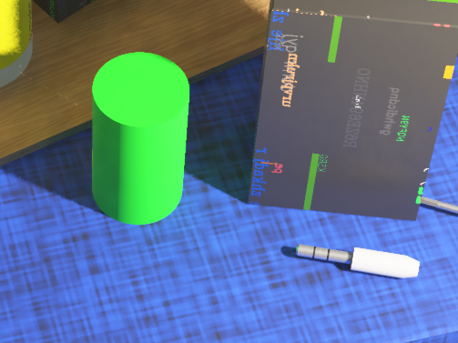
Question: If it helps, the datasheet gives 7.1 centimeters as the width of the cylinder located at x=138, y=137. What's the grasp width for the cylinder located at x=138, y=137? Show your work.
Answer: True size = 7.1 cm (as stated)
So the width is 7.1 cm.
